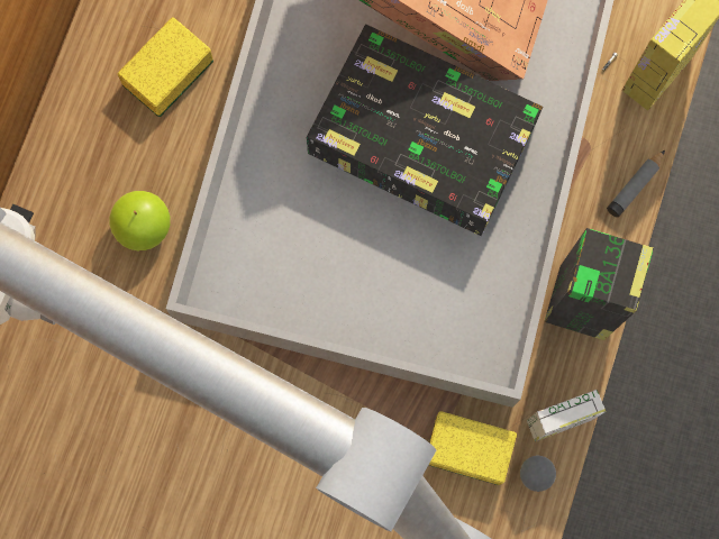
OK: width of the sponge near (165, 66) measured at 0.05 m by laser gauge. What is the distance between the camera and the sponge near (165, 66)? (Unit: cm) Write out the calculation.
Real span = 5.0 cm, as given
Edge pixels: (143, 45), (188, 88)
Span in the image = sqrt((188 - 143)**2 + (88 - 45)**2) = 62 px
Focal length ~ 1420 px
Distance from the camera = focal length * real span / span in the image = 1420 * 5.0 / 62 = 114.5 cm
